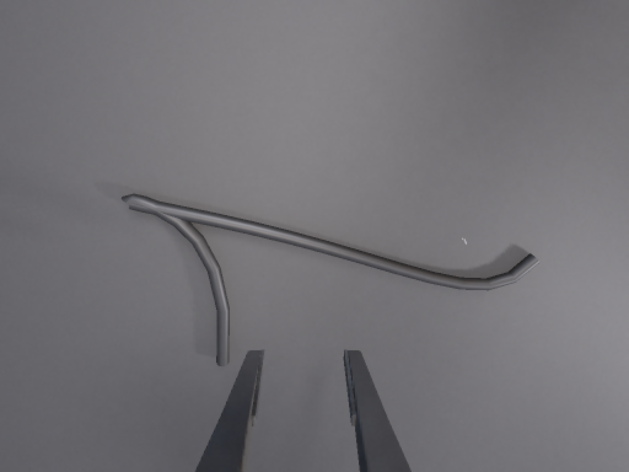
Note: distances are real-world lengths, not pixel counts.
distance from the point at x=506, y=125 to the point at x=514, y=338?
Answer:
Approximately 11.9cm
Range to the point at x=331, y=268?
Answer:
Approximately 18.2cm
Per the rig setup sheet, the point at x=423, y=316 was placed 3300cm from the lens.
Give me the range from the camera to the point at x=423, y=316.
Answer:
That 3300cm doesn't fit this picture. I'd estimate 19.9cm.
